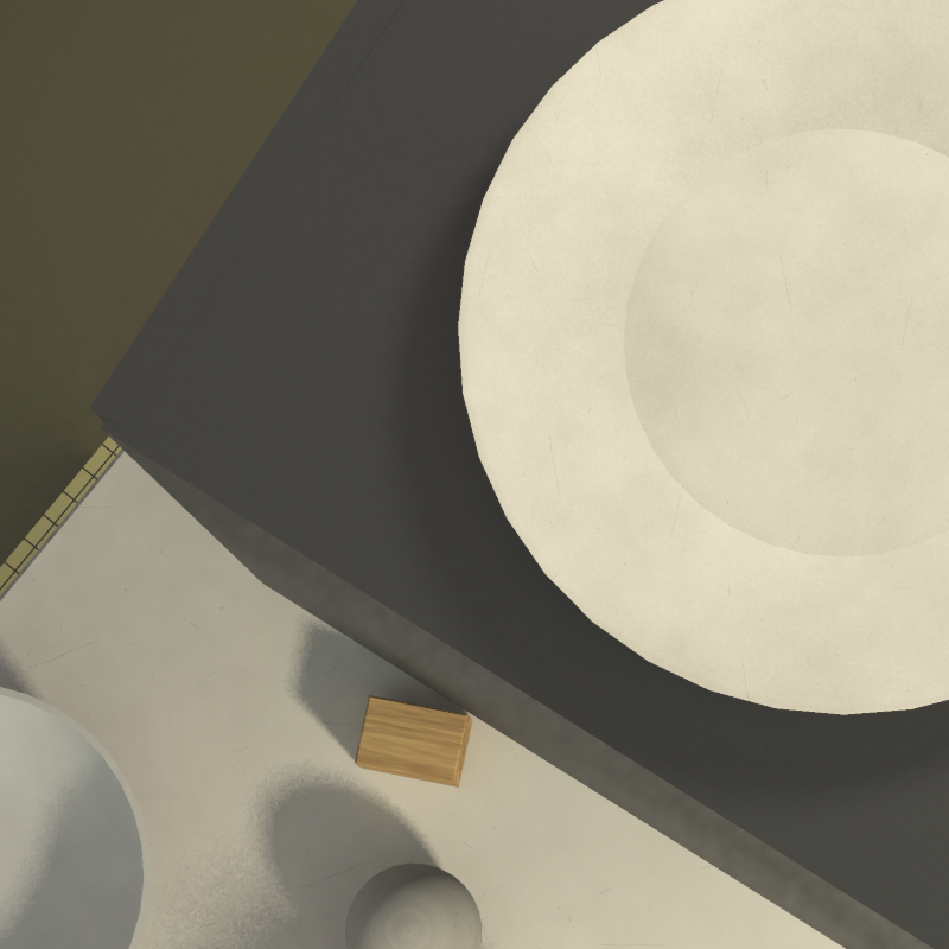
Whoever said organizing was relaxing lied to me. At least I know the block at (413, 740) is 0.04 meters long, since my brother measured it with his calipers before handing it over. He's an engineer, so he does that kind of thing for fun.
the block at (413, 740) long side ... 0.04 meters
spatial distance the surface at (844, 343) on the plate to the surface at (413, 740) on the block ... 0.388 meters
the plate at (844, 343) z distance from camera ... 0.986 meters
